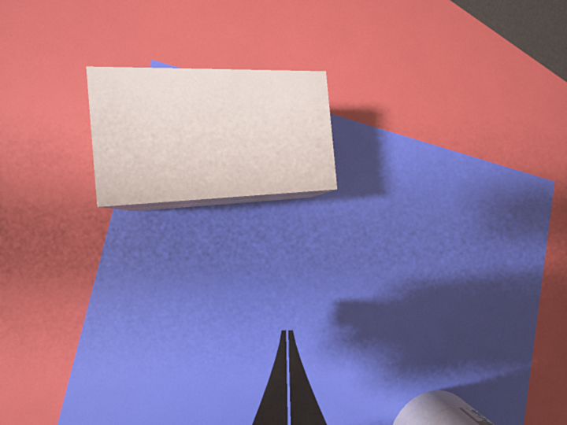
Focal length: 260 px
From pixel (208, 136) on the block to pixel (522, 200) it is 20.4 cm.
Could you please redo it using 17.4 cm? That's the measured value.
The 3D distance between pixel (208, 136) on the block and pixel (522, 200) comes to 17.4 cm.
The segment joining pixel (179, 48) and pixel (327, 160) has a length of 8.6 cm.
